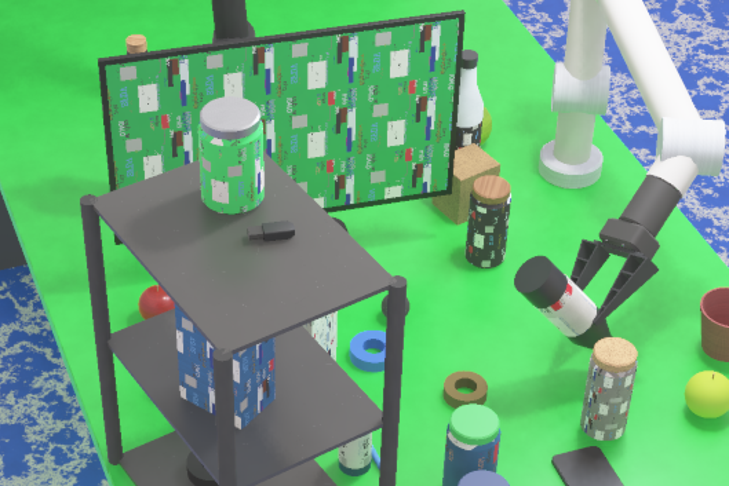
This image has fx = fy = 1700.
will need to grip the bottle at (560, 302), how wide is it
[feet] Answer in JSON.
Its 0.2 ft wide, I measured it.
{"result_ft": 0.2}

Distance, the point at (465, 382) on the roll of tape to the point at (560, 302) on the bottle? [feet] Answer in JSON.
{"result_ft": 0.7}

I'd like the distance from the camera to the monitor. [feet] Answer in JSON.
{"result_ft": 8.7}

